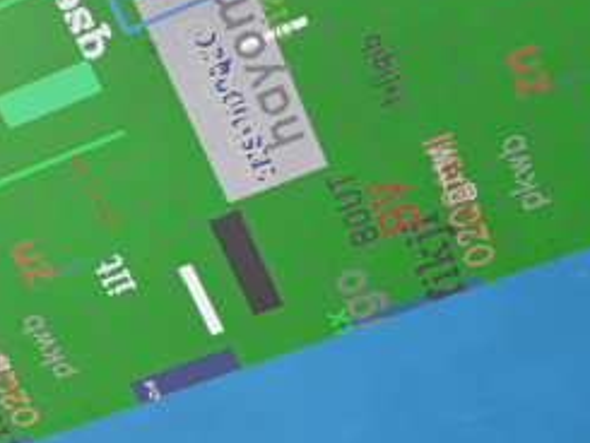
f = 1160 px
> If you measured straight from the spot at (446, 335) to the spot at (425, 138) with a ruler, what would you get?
Taking depth into account, the spot at (446, 335) and the spot at (425, 138) are 3.4 in apart.
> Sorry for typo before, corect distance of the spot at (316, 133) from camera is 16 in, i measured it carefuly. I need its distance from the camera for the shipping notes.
The spot at (316, 133) is at a depth of 16 in.
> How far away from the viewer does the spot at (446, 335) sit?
Seen from the camera, the spot at (446, 335) lies at a depth of 18.1 in.
